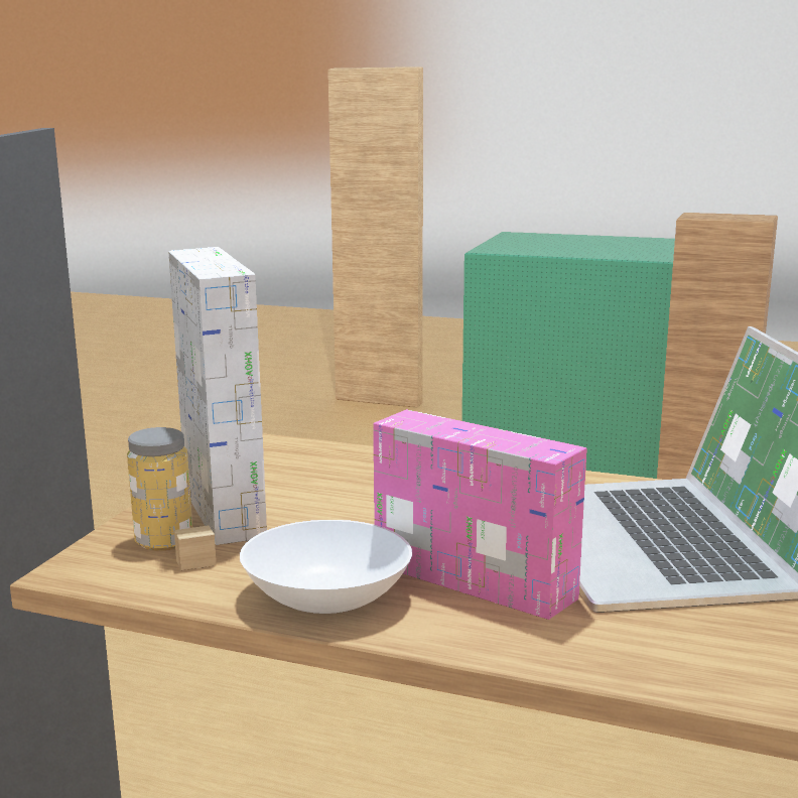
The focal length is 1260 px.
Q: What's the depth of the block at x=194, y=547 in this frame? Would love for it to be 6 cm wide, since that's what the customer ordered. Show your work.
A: Physical size ≈ 4.3 cm
Endpoints: (175, 550), (214, 545)
Apparent size = √((214 − 175)² + (550 − 545)²) = 39 px
Distance from the camera = focal length × physical size / apparent size = 1260 × 4.3 / 39 = 138.9 cm
